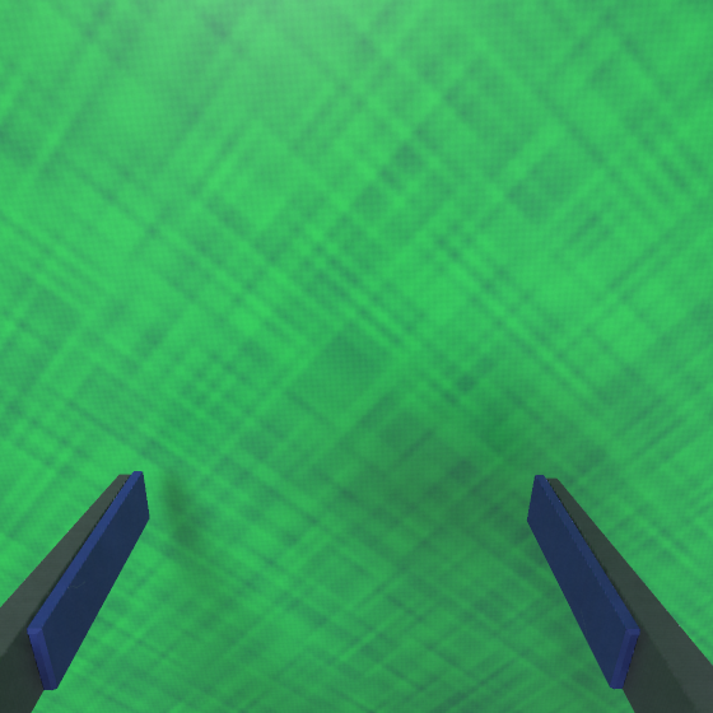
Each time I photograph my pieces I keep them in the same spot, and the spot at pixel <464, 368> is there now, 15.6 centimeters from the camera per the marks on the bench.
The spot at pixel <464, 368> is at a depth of 15.6 centimeters.
